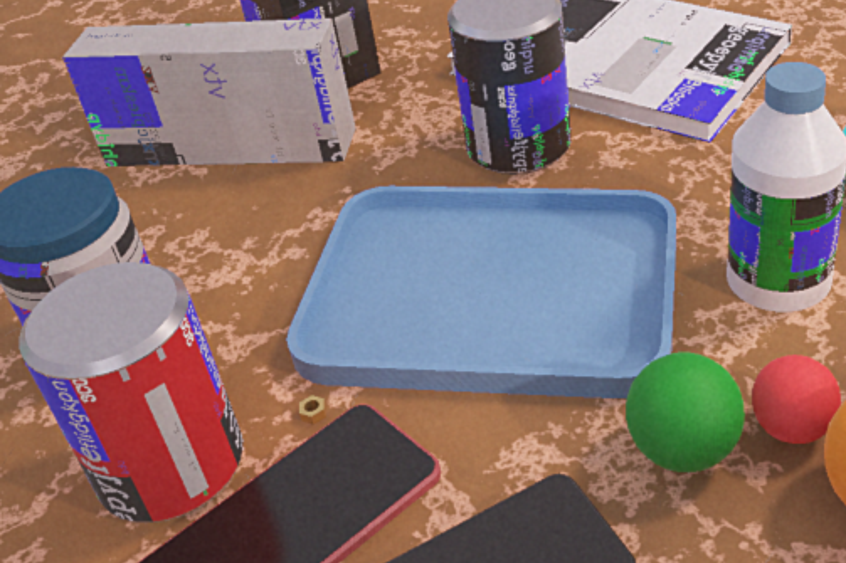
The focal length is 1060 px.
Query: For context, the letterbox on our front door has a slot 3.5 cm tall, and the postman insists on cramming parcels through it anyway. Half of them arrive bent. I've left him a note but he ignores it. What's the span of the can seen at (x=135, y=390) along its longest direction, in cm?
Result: 12.6
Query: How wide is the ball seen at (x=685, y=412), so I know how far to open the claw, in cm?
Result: 5.4
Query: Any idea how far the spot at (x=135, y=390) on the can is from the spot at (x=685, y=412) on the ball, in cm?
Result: 24.3
